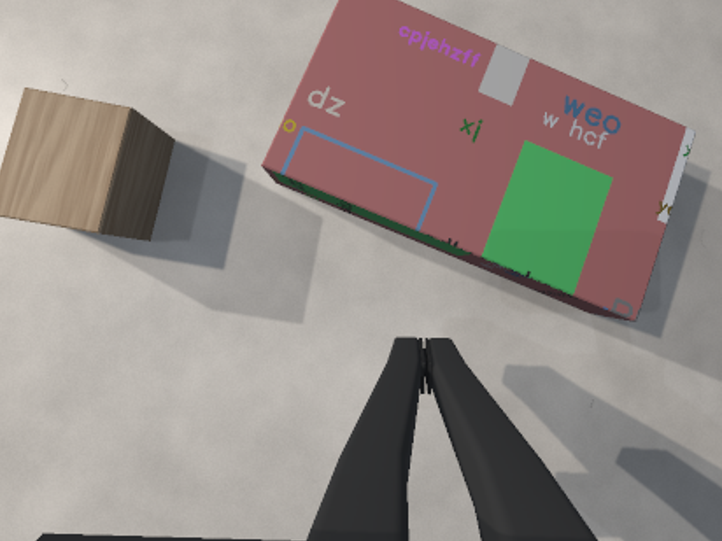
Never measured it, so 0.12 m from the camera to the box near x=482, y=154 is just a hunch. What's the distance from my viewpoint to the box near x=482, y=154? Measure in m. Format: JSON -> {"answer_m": 0.179}
